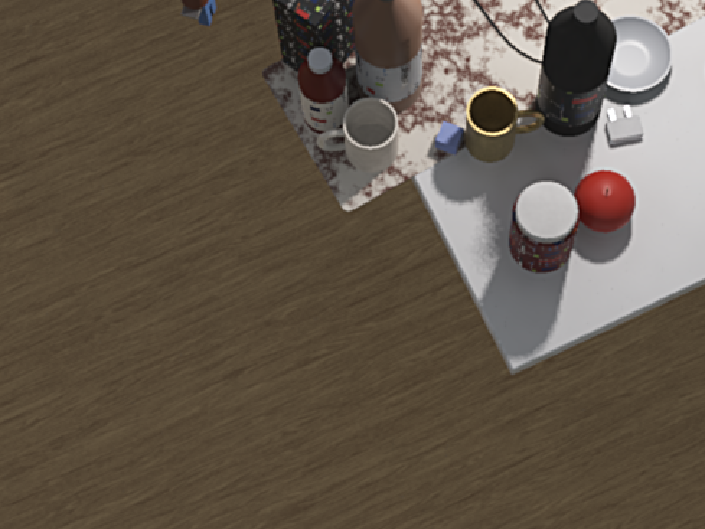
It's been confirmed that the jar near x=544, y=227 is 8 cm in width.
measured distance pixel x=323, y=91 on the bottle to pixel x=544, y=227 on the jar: 33 cm
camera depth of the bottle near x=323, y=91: 256 cm
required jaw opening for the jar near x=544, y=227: 8 cm
